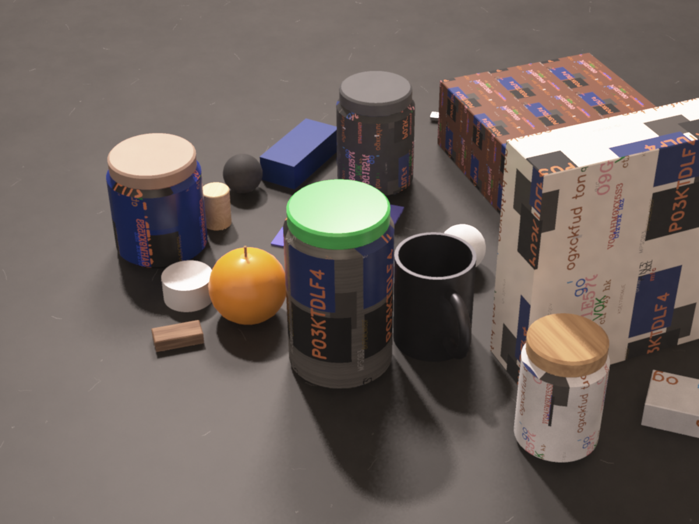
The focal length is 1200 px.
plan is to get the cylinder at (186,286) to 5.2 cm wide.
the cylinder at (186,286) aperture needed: 3.9 cm
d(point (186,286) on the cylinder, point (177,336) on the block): 5.5 cm
